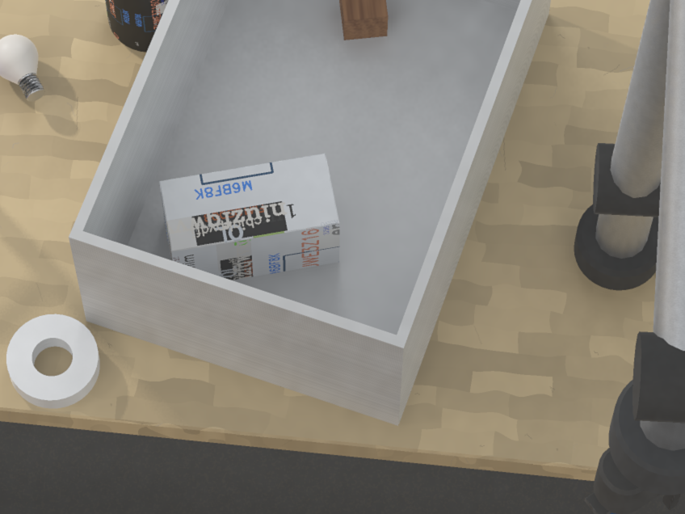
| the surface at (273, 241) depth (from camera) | 2.24 m. |
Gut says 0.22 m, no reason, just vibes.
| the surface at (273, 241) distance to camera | 2.24 m. |
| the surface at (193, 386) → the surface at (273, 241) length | 0.13 m. |
